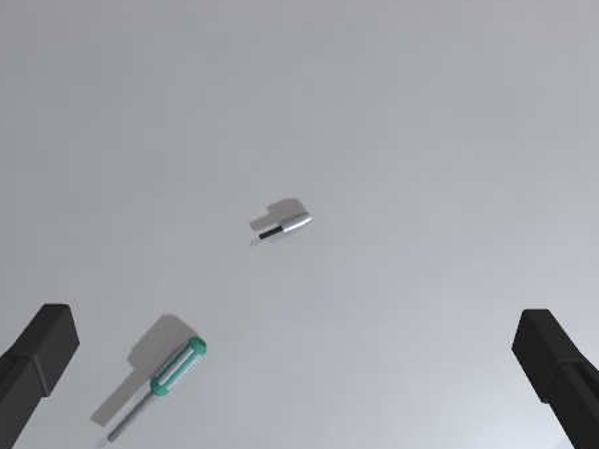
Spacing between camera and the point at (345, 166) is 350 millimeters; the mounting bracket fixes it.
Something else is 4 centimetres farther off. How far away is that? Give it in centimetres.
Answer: 39 centimetres
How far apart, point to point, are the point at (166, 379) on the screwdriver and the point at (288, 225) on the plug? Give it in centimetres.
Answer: 14.5 centimetres
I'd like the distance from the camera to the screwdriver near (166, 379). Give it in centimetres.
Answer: 35 centimetres
